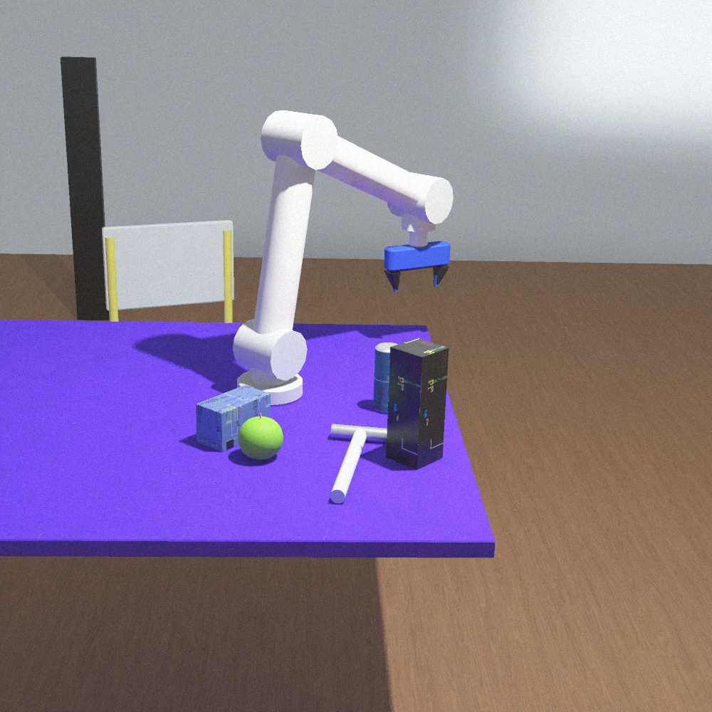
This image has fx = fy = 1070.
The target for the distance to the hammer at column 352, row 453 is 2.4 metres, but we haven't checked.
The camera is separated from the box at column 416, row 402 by 1.84 metres.
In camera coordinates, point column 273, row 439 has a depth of 1.87 metres.
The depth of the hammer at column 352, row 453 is 1.88 metres.
